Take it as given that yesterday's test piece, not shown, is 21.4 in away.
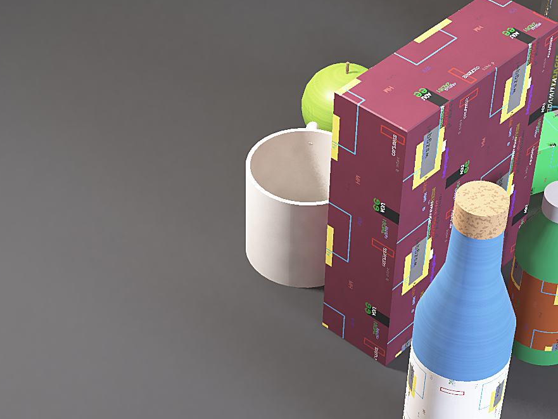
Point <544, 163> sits 44.6 in from the camera.
